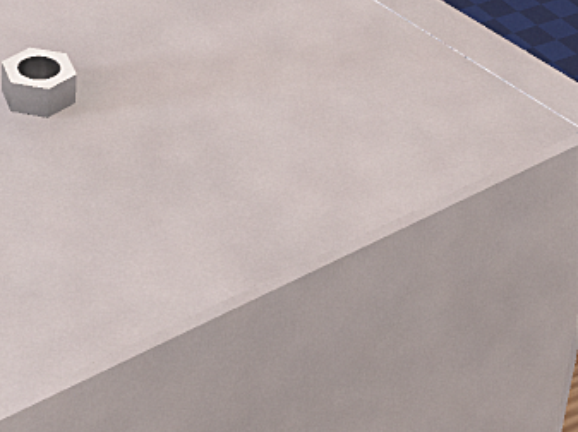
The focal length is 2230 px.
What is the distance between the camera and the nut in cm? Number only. 63.2
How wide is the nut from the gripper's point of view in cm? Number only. 2.1
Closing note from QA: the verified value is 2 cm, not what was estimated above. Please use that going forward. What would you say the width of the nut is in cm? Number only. 2
